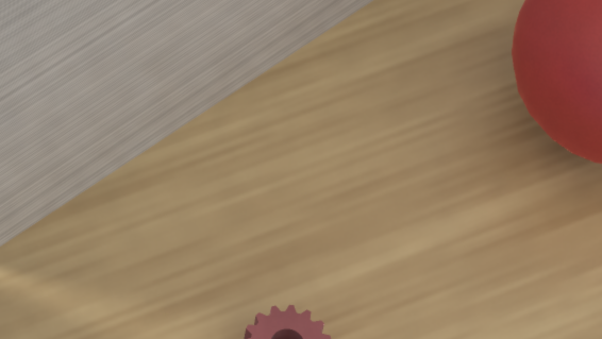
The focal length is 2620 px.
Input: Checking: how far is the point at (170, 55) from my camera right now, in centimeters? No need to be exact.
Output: 75 cm
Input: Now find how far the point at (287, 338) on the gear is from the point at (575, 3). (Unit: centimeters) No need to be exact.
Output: 13 cm
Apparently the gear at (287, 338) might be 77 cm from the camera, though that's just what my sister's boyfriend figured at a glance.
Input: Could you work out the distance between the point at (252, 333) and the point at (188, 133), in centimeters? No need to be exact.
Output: 8 cm
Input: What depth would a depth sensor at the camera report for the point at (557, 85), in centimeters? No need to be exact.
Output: 76 cm
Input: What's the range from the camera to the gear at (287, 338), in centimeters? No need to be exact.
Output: 75 cm
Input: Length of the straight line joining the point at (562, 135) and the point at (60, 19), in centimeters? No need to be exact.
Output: 17 cm
